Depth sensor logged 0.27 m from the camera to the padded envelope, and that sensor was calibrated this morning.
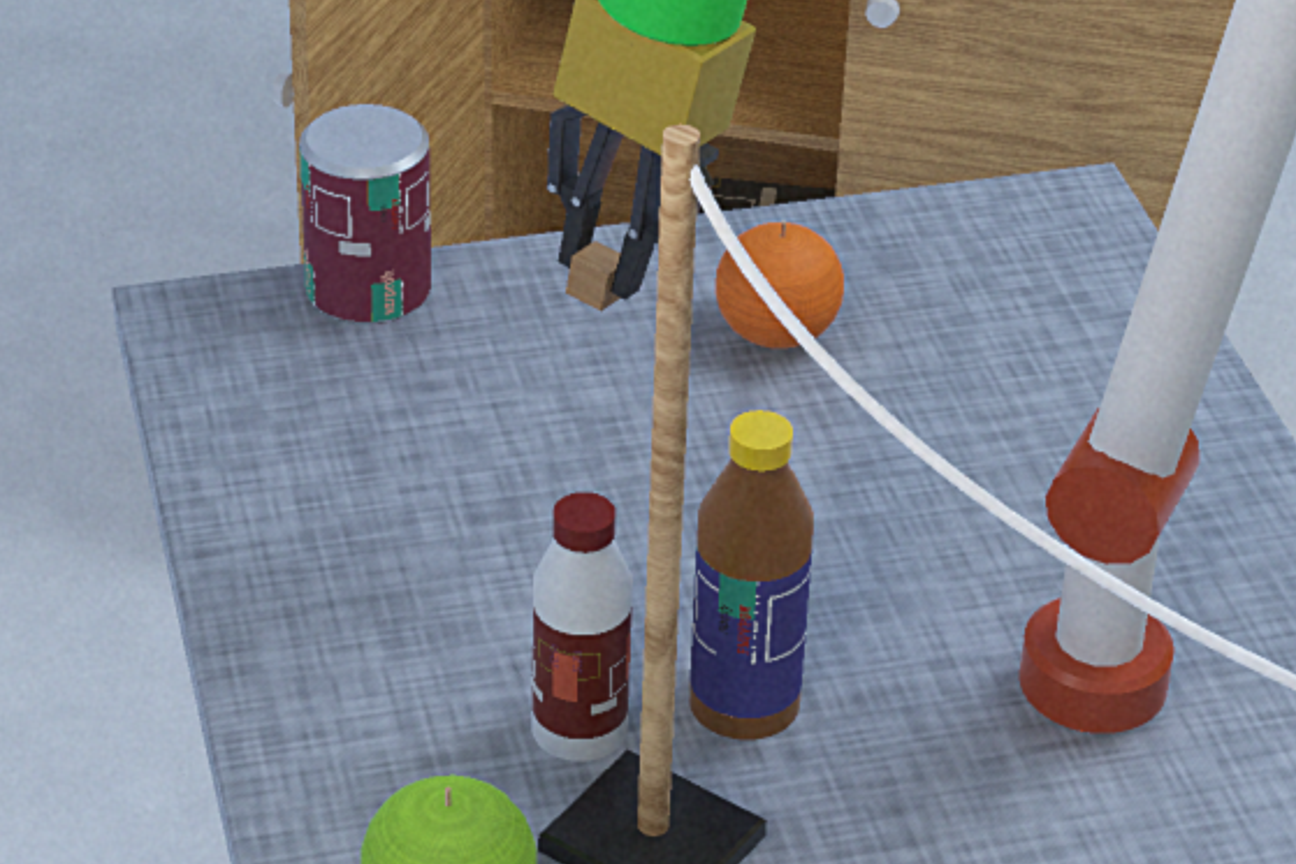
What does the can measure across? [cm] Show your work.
Depth ≈ 188.9 cm
Edge pixels: (302, 217), (429, 211)
Apparent span = √((429 − 302)² + (217 − 211)²) = 127 px
Focal length ≈ 3300 px
Actual span = depth × apparent span ÷ focal length = 188.9 × 127 ÷ 3300 = 7.3 cm
